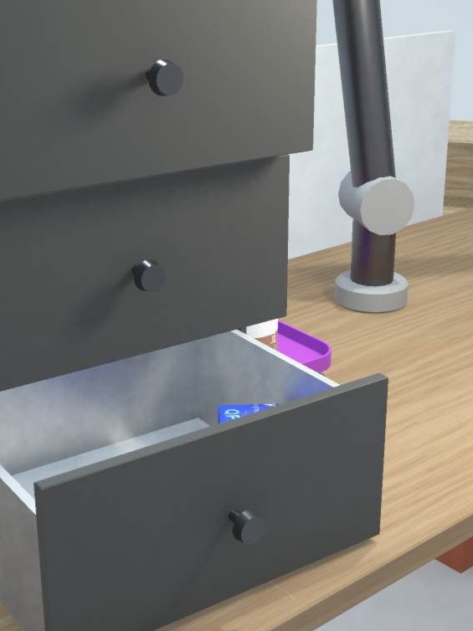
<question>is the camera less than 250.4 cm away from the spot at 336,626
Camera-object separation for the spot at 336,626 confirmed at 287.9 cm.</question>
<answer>No</answer>
